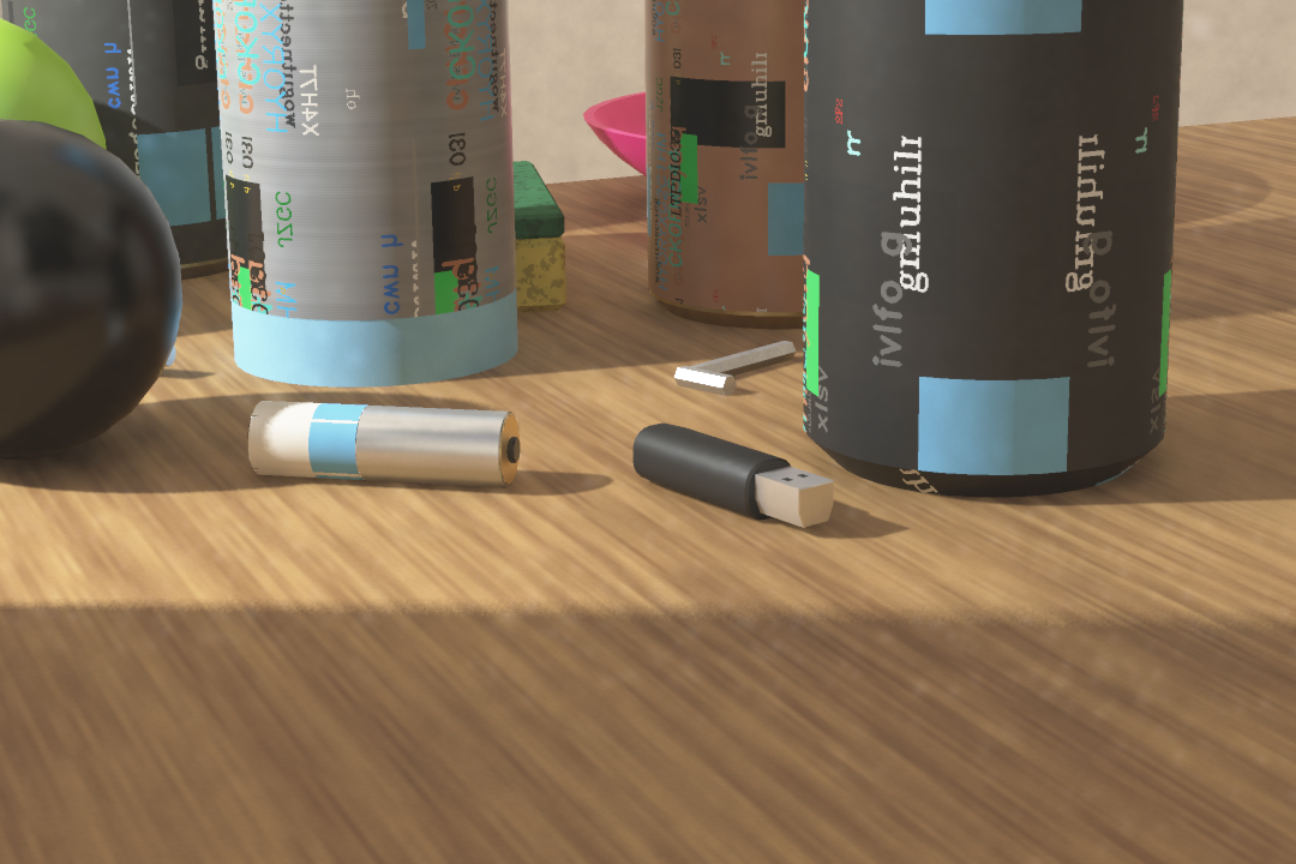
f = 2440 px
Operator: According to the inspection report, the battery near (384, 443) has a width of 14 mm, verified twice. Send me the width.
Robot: 14 mm
